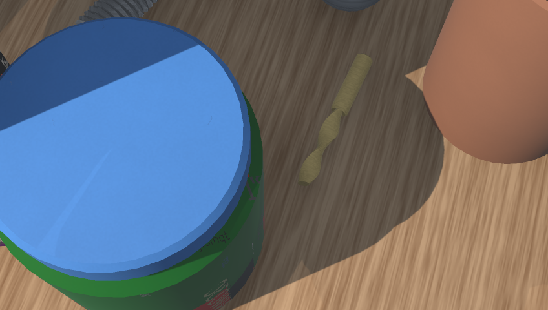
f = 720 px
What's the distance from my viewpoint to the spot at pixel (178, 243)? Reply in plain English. Maybe 7.8in.
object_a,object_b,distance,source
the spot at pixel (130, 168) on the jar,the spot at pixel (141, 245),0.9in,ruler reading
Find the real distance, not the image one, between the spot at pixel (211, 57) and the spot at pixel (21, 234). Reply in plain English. Straight line: 2.9in.
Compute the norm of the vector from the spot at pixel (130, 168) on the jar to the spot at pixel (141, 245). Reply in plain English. From what you told me, 0.9in.
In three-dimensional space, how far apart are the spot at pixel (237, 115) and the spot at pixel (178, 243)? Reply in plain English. I get 1.6in.
